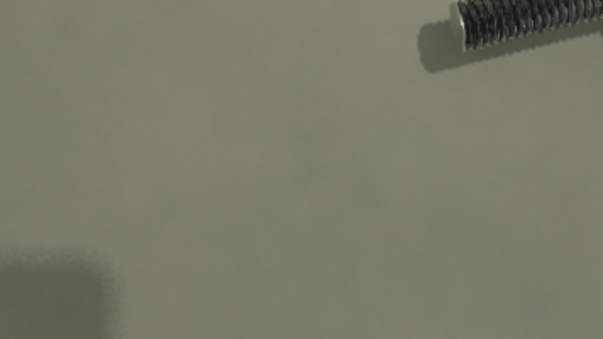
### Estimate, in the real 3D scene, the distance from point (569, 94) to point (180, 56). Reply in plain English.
It comes to 6.4 centimeters.

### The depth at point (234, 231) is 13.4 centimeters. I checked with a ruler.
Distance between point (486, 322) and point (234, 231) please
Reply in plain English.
It comes to 4.6 centimeters.

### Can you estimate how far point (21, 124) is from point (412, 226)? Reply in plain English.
6.7 centimeters

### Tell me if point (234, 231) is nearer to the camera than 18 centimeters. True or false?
true

